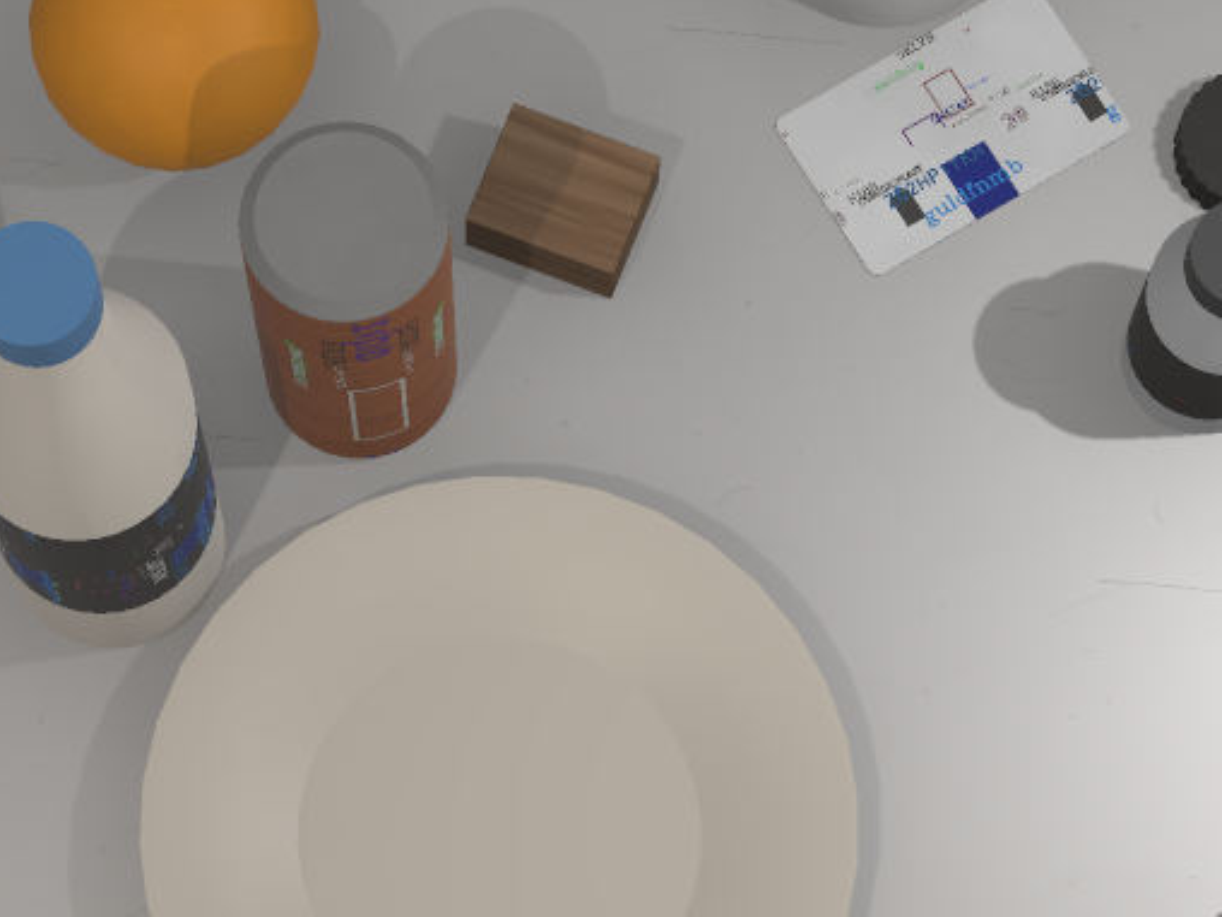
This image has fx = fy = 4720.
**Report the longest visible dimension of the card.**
Roughly 8.5 cm

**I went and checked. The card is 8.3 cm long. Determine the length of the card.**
8.3 cm

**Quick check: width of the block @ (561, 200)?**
Roughly 4.5 cm

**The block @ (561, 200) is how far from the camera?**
Roughly 126.7 cm

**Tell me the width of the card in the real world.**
Roughly 5.2 cm

